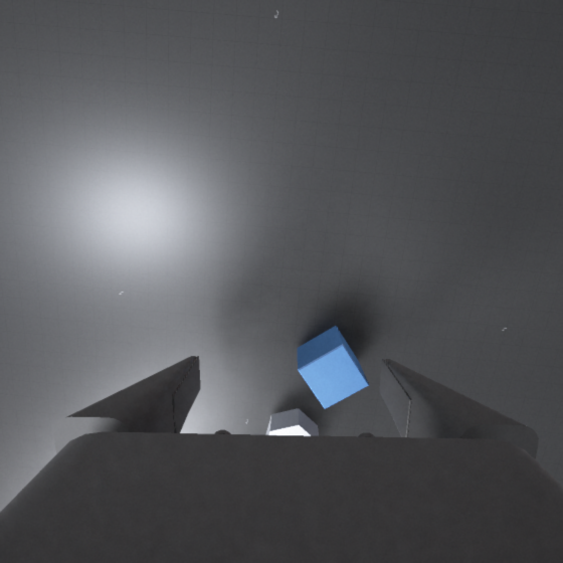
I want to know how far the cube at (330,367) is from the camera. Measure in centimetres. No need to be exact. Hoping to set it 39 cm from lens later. 13
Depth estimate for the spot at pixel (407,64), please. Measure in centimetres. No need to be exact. 13
